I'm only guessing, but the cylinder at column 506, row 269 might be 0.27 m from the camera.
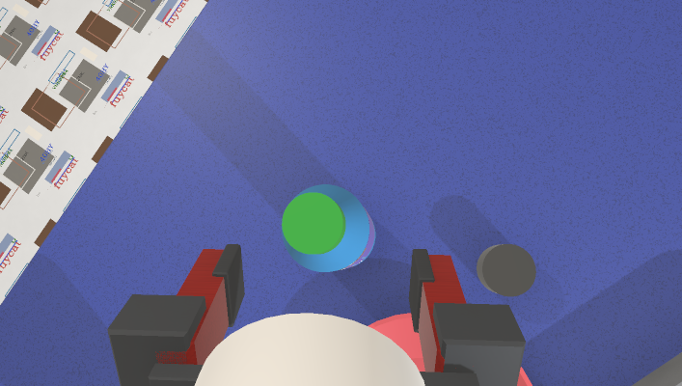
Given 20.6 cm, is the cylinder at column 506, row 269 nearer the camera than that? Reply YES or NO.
NO
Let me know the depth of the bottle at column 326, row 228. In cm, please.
~22.9 cm
